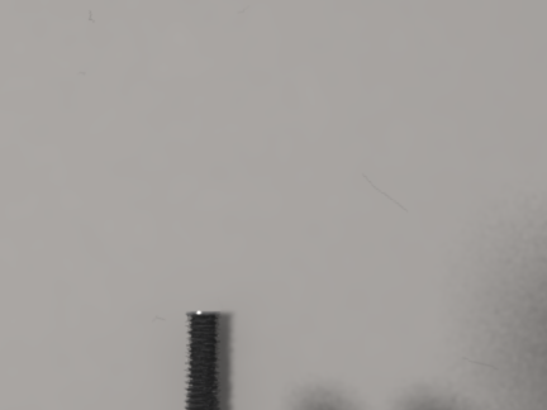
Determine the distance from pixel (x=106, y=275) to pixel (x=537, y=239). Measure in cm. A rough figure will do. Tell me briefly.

Close to 10 cm.

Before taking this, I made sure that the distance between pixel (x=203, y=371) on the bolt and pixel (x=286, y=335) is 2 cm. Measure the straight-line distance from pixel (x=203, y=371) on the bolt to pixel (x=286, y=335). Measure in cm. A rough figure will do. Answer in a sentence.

I get 2 cm.

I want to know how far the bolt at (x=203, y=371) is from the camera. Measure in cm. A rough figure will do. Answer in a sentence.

It's 14 cm away.

